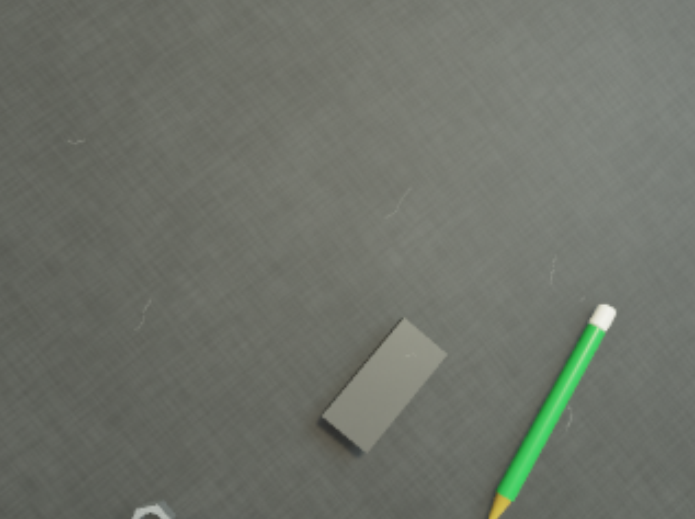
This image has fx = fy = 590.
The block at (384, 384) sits 26 cm from the camera.
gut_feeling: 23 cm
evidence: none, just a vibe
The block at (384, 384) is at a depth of 26 cm.
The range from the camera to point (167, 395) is 28 cm.
